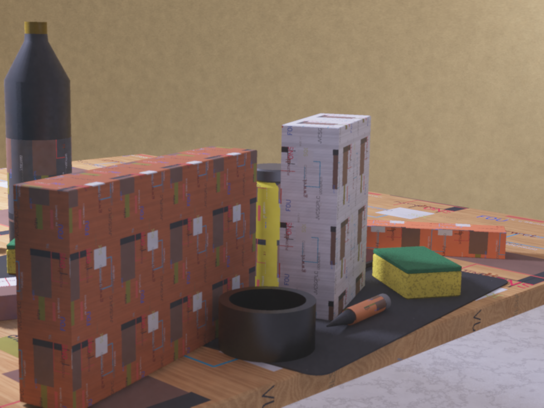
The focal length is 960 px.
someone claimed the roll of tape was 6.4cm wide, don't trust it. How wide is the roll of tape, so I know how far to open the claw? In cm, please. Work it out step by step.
Distance: about 92.2 cm
Opposite edges: (218, 324), (315, 324)
Size in pixels = 315 - 218 = 97 px
True size = distance * size in pixels / focal length = 92.2 * 97 / 960 = 9.3 cm
